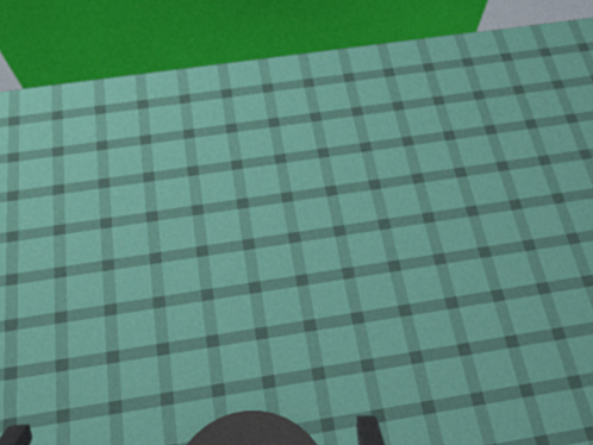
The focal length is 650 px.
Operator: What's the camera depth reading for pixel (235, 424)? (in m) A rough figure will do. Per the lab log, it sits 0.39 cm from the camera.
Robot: It looks closer to 0.39 meters, so I'd double-check that 0.39 cm.
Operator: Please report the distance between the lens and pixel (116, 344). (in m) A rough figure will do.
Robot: roughly 0.41 meters
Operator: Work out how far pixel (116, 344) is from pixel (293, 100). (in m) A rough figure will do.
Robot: roughly 0.22 meters
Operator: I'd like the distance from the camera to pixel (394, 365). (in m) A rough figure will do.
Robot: roughly 0.41 meters
